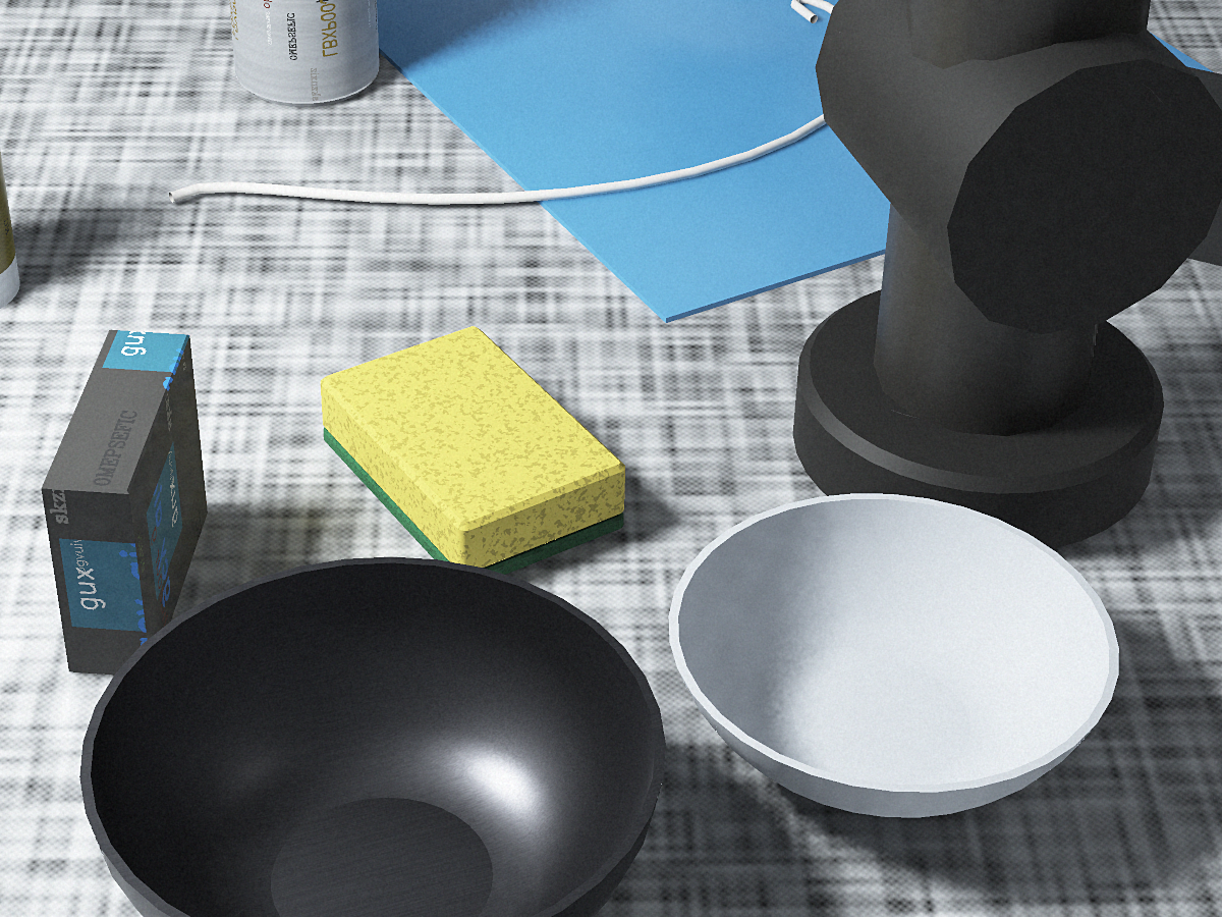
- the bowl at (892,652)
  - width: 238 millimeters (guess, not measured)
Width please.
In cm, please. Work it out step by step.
Distance ≈ 75.7 cm
Edge pixels: (673, 655), (1118, 655)
Size in the image = 1118 − 673 = 445 px
Focal length ≈ 2440 px
Physical size = distance × size in the image ÷ focal length = 75.7 × 445 ÷ 2440 = 13.8 cm
